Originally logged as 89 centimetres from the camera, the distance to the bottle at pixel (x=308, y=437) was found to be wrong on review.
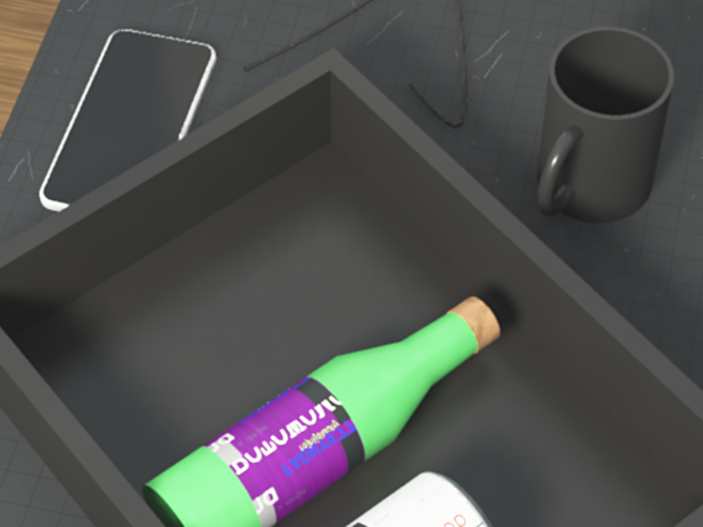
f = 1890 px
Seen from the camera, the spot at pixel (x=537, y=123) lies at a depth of 128.4 centimetres.
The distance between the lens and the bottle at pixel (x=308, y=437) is 107.1 centimetres.
